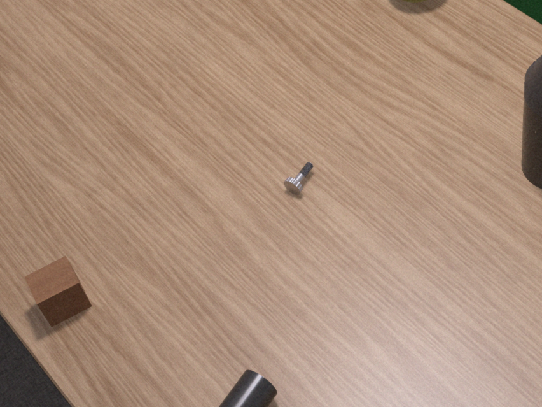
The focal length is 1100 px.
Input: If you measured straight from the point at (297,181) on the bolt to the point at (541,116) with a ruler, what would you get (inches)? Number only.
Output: 9.3
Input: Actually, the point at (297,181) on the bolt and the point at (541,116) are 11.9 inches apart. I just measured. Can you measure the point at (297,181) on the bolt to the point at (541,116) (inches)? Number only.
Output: 11.9
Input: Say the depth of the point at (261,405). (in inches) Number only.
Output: 45.5
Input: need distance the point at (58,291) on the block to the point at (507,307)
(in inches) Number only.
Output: 20
